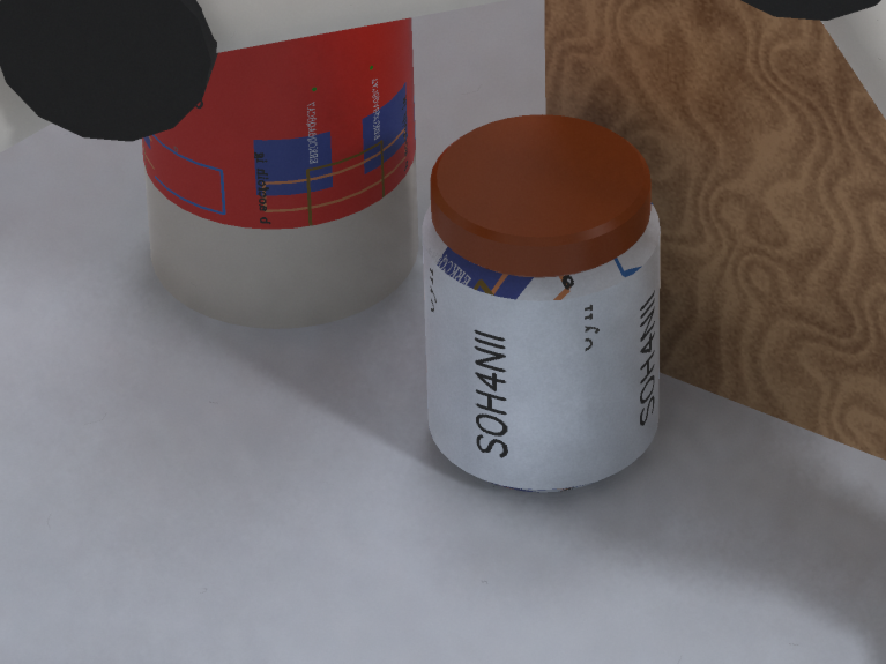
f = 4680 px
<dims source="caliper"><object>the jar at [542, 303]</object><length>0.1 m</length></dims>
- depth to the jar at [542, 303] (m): 1.2
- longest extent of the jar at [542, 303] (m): 0.1
